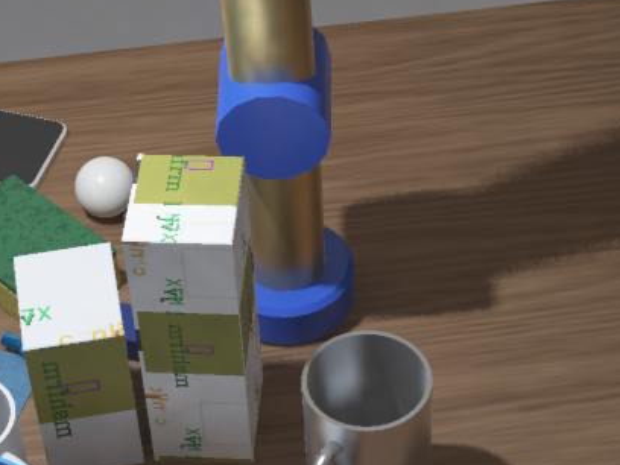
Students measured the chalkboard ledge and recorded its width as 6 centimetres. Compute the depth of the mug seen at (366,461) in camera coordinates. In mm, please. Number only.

1197

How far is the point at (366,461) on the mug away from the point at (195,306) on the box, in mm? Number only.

135

